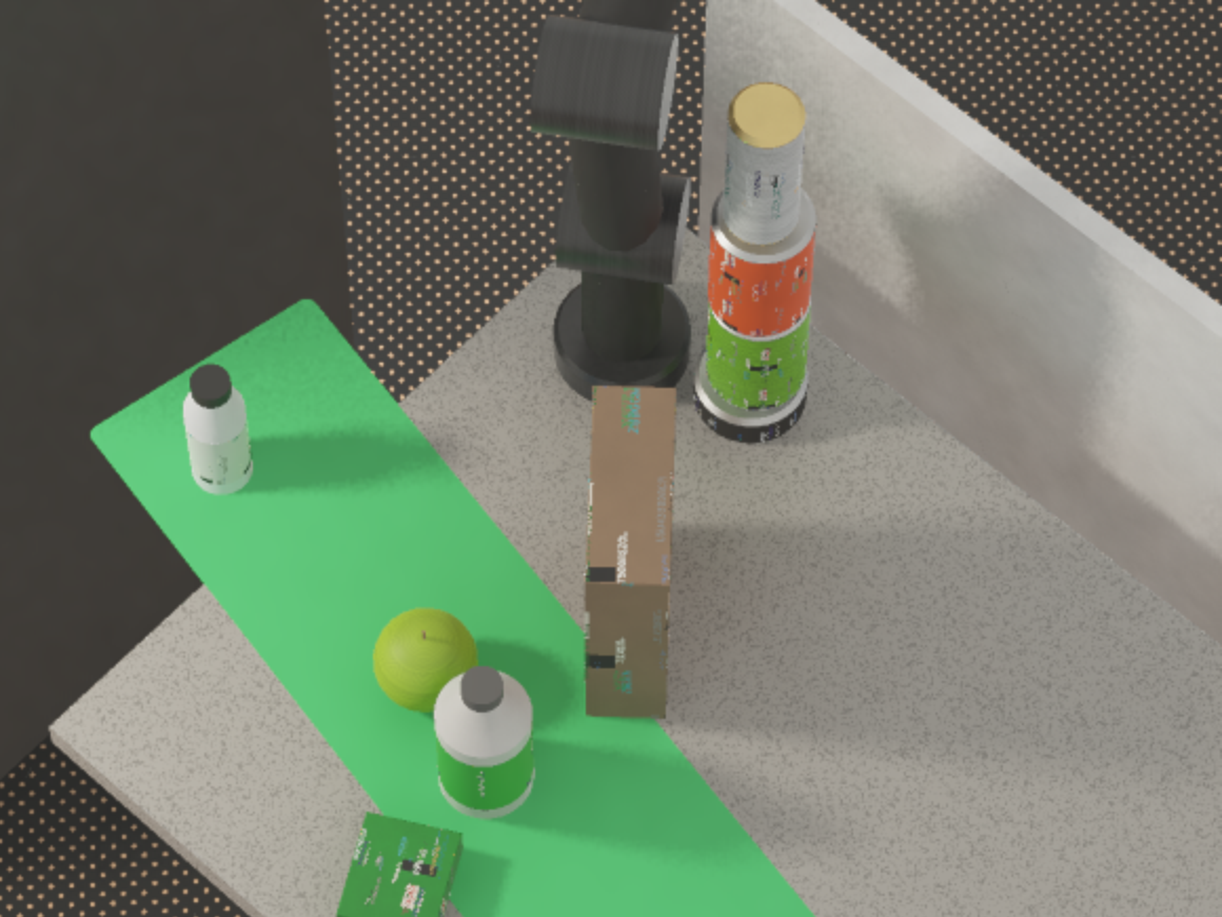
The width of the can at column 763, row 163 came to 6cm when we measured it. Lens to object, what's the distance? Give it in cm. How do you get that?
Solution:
Real size ≈ 6.0 cm (from the question)
Edges: (725, 161), (801, 165)
Size in pixels = sqrt((801 - 725)^2 + (165 - 161)^2) = 76 px
Focal length ≈ 4820 px
Distance = focal length * real size / size in pixels = 4820 * 6.0 / 76 = 380.5 cm
